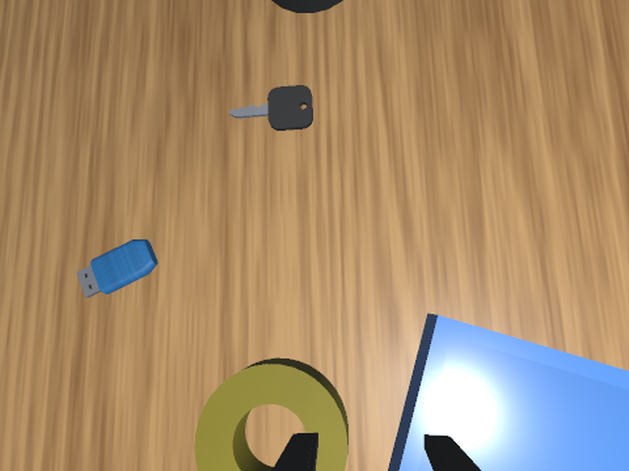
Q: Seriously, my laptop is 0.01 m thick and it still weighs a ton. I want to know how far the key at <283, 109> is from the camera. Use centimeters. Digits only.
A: 20.9
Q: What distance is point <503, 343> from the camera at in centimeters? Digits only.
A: 15.7
